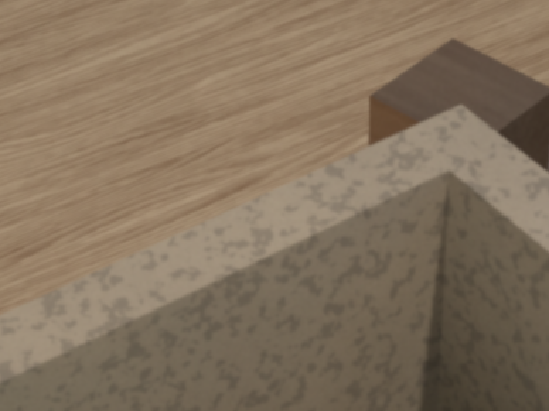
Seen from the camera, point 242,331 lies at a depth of 36 centimeters.
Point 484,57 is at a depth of 47.3 centimeters.
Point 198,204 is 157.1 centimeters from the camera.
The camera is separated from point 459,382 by 40.8 centimeters.
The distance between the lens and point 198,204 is 157.1 centimeters.
